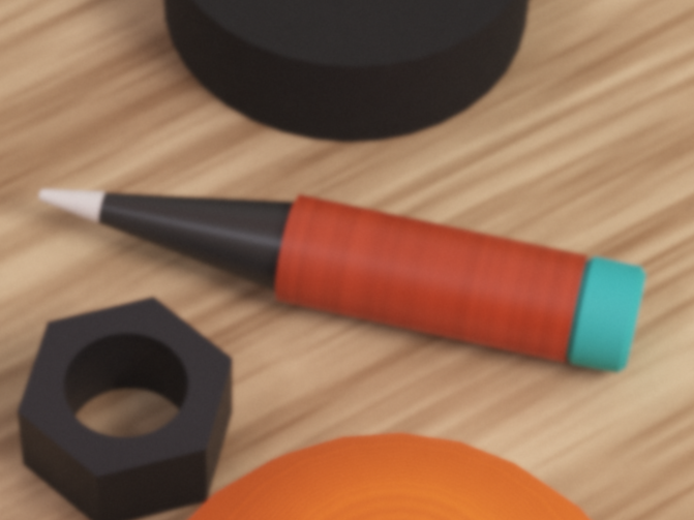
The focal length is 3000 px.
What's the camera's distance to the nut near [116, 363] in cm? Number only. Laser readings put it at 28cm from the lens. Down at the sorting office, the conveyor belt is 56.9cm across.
28
